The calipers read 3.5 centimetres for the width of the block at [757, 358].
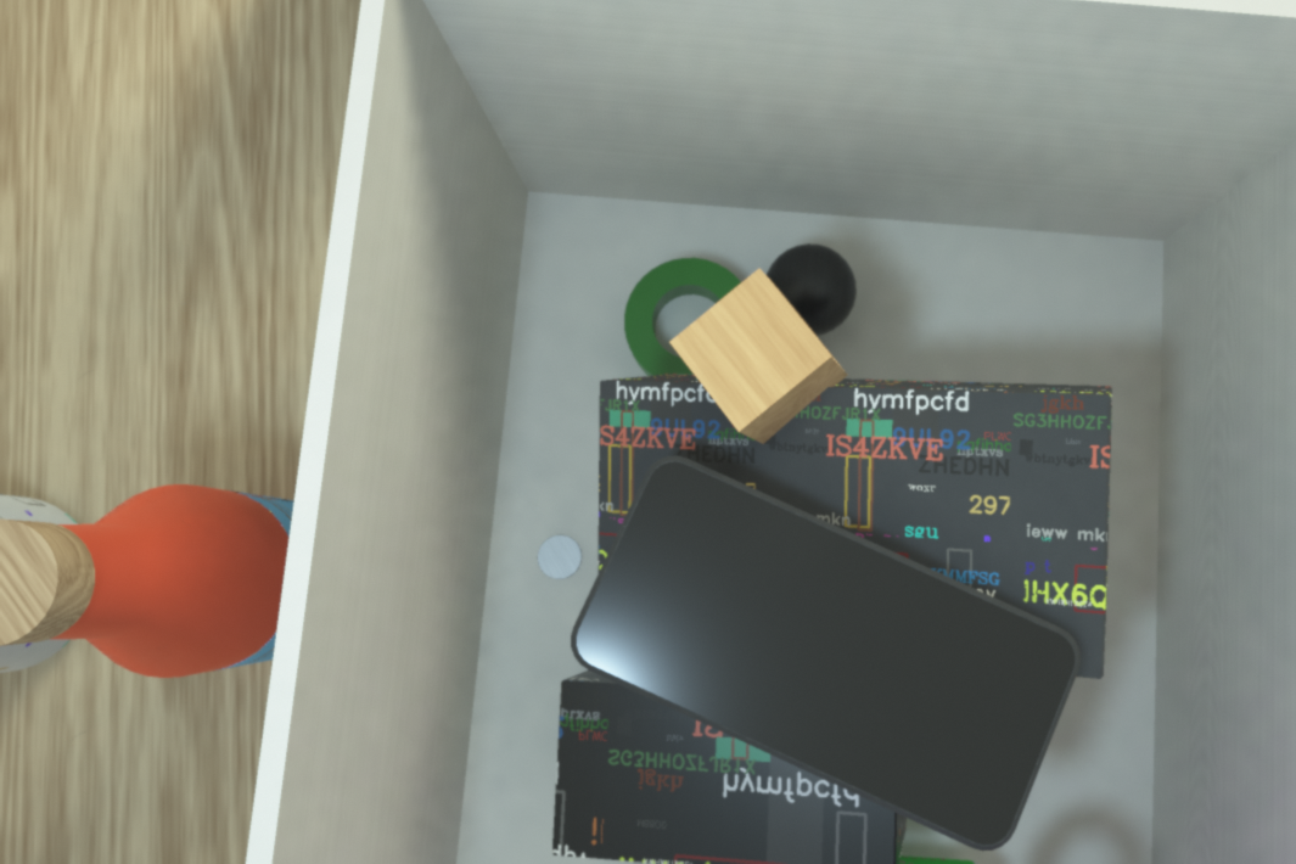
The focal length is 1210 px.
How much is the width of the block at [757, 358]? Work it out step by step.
Real span: about 3.5 cm, as given
So the width is 3.5 cm.
